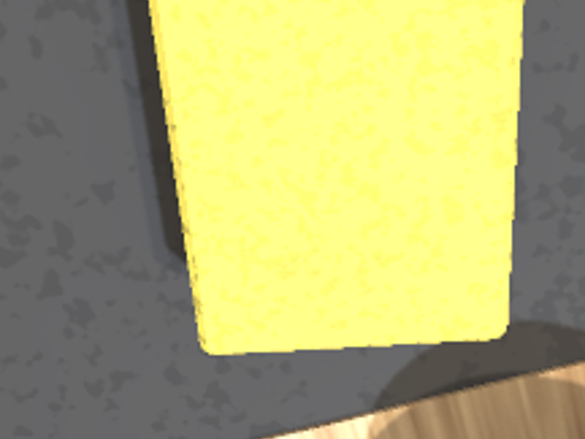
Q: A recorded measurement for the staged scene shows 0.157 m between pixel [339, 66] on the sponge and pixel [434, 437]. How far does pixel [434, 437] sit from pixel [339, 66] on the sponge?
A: 0.157 m
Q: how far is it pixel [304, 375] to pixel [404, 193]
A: roughly 0.099 m
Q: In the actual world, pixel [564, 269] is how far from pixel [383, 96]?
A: roughly 0.104 m
